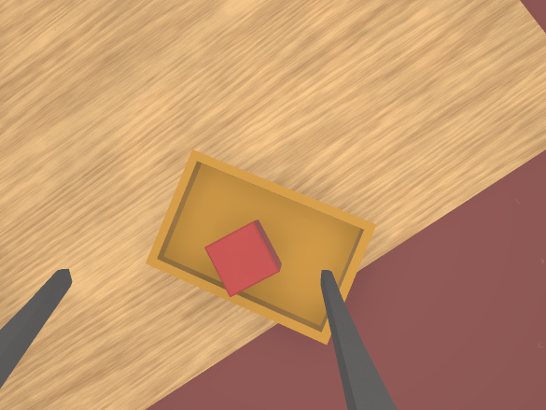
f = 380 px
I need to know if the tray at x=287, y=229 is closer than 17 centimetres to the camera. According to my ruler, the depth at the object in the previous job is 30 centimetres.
Nope
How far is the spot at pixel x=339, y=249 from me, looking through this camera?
27.5 centimetres
